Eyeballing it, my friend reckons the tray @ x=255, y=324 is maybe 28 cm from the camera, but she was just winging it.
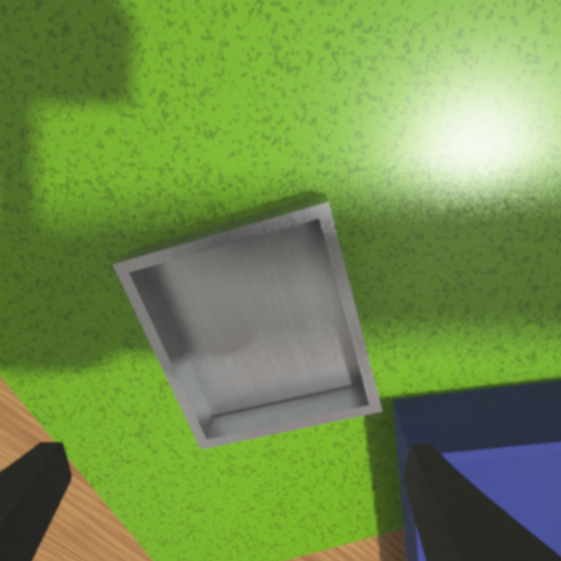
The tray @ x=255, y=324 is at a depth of 18.5 cm.
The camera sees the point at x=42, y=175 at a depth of 17 cm.
